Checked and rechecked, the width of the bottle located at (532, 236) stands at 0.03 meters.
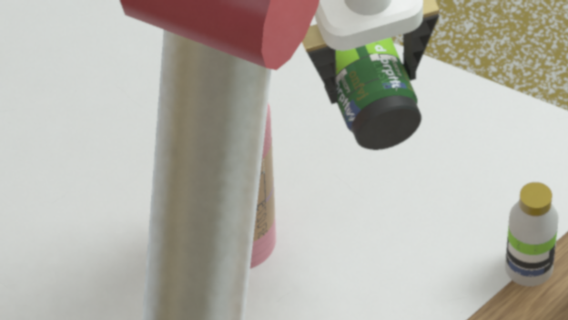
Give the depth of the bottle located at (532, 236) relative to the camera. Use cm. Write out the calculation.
Physical size: about 3.0 cm, as given
Edge pixels: (508, 231), (556, 236)
Size in the image = sqrt((556 - 508)^2 + (236 - 231)^2) = 48 px
Focal length: about 2410 px
Depth = focal length * physical size / size in the image = 2410 * 3.0 / 48 = 150.6 cm
